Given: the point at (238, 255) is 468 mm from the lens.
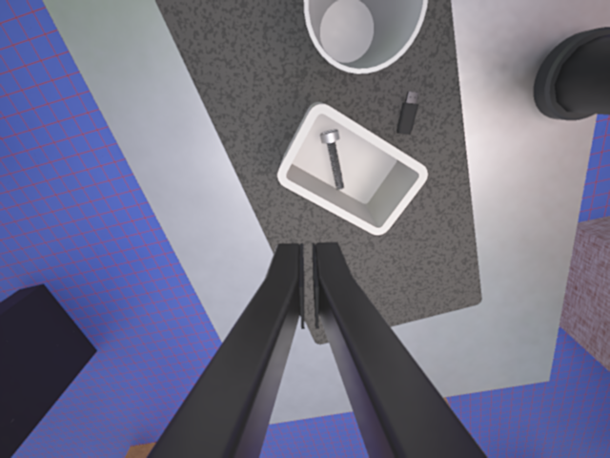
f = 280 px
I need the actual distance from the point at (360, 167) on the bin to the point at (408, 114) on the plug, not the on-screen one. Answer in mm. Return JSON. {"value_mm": 90}
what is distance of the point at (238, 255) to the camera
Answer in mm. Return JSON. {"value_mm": 468}
